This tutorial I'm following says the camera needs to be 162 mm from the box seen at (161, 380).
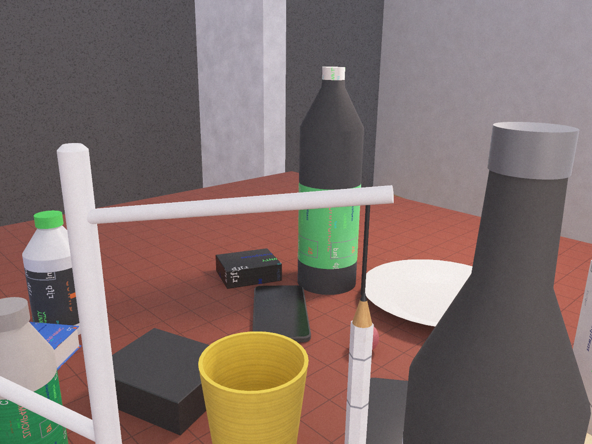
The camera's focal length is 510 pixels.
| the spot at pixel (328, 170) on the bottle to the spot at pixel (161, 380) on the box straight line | 339 mm |
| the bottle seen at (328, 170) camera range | 679 mm |
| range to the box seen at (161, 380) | 480 mm |
